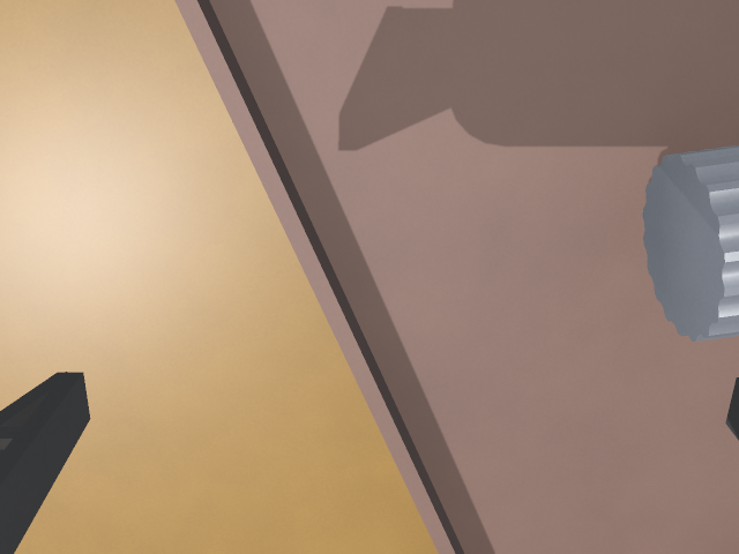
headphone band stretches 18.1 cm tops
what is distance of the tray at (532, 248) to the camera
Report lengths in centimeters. 21.3 cm.
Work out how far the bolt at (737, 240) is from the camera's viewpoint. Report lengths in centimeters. 16.6 cm.
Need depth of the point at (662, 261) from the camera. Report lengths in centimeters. 20.1 cm.
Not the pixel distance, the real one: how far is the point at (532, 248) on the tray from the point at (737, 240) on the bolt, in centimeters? 5.8 cm.
